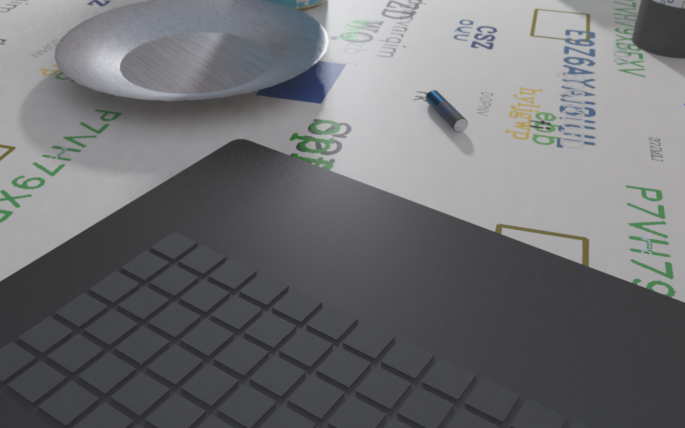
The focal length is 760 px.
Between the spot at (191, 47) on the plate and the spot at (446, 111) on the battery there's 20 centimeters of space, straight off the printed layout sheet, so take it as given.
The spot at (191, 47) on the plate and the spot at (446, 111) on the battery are 20 centimeters apart.
